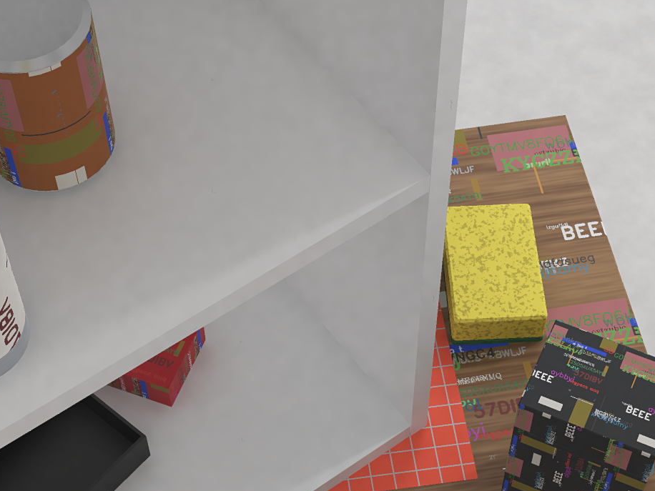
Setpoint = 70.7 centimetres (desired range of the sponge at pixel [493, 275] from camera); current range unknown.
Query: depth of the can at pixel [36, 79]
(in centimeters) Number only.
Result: 76.8
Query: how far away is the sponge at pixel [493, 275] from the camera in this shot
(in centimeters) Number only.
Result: 115.8
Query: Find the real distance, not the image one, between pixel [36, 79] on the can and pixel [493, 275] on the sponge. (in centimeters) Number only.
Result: 49.4
